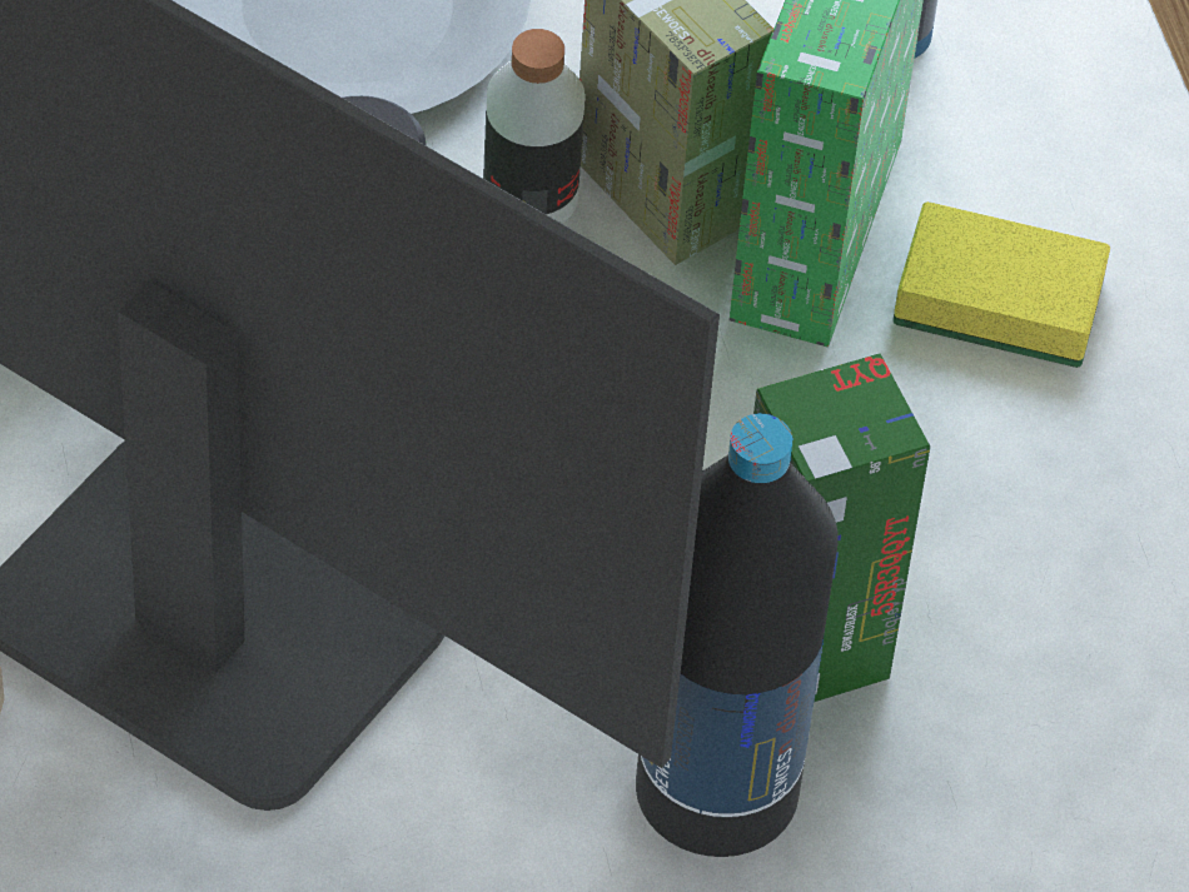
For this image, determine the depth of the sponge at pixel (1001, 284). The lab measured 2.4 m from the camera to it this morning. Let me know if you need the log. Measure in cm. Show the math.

Distance from the camera ~ 240.0 cm (as stated)
There's nothing to calculate: the depth is 240.0 cm.
